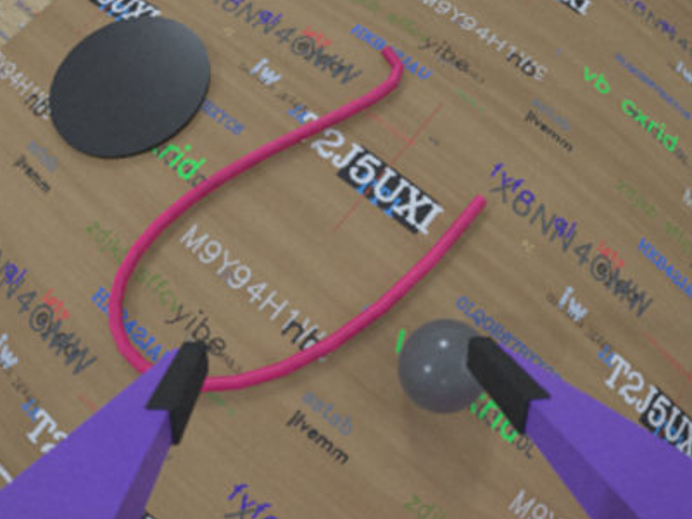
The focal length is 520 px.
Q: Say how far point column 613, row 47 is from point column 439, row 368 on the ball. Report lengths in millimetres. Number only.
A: 247
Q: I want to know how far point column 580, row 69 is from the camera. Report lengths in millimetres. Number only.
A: 284
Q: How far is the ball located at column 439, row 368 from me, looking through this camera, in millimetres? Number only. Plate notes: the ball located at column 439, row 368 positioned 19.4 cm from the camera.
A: 194
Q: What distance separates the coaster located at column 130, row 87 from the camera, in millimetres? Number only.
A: 254
